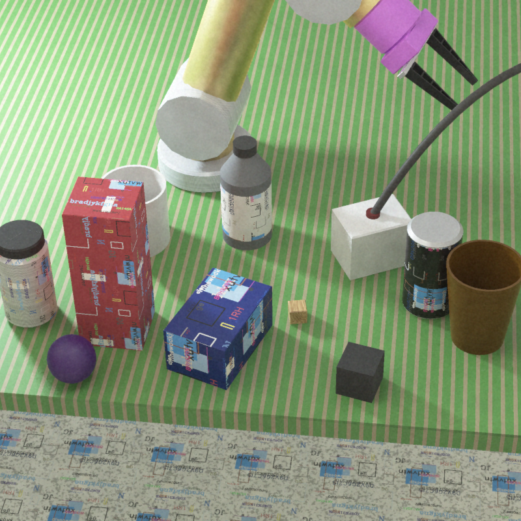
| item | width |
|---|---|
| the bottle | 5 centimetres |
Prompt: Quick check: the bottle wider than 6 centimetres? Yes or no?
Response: no

